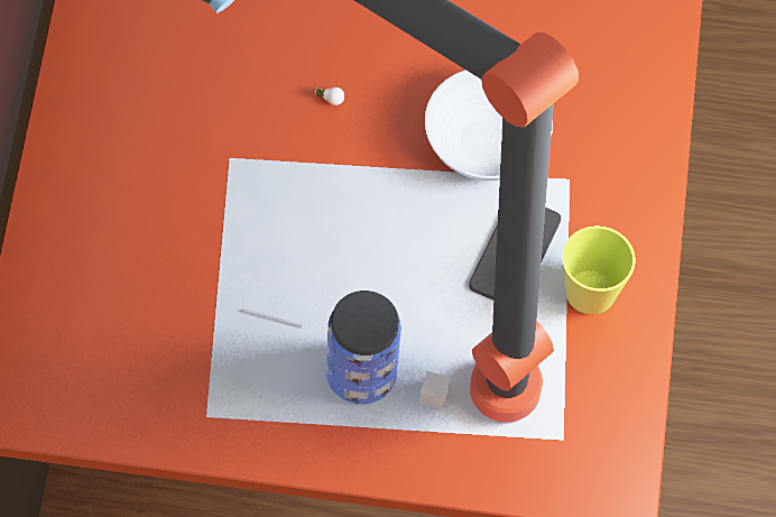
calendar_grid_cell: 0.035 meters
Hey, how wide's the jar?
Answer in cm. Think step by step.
Distance: about 313.4 cm
Edge pixels: (328, 345), (398, 348)
Size in the image = sqrt((398 - 328)^2 + (348 - 345)^2) = 70 px
Focal length: about 2660 px
Actual size = distance * size in the image / focal length = 313.4 * 70 / 2660 = 8.2 cm
